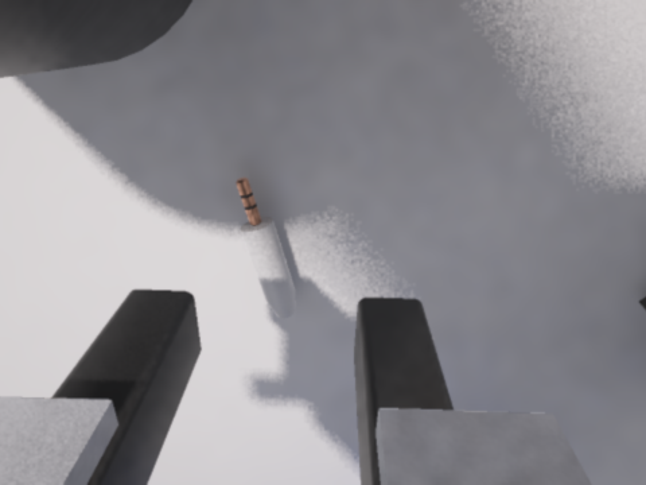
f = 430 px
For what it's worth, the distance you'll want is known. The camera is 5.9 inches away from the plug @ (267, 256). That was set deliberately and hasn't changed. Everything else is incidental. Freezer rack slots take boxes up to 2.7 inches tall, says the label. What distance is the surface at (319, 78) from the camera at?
Roughly 5.3 inches

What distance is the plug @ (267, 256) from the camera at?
5.9 inches

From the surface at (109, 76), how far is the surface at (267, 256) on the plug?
Roughly 3 inches

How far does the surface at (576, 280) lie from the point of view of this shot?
Roughly 6.4 inches

